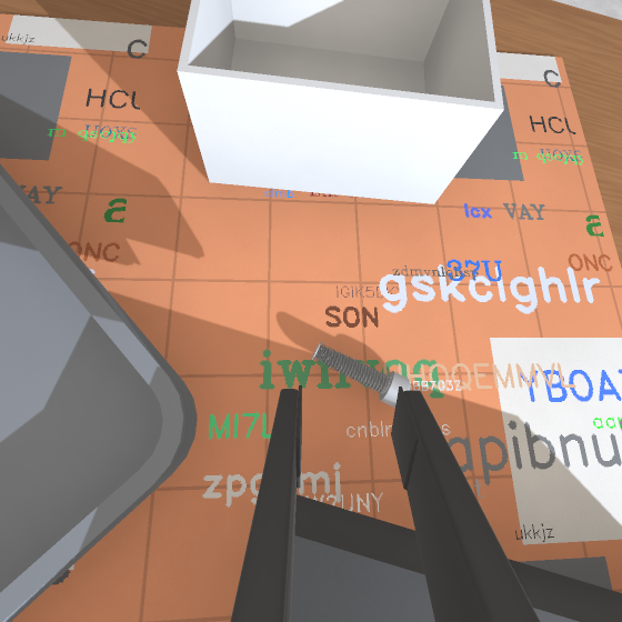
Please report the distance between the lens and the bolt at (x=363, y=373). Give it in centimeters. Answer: Approx. 13.6 centimetres.
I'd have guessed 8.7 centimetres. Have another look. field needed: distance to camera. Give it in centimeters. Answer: Approx. 13.6 centimetres.
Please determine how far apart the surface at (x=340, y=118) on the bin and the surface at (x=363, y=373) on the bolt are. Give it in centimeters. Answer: Approx. 9.2 centimetres.
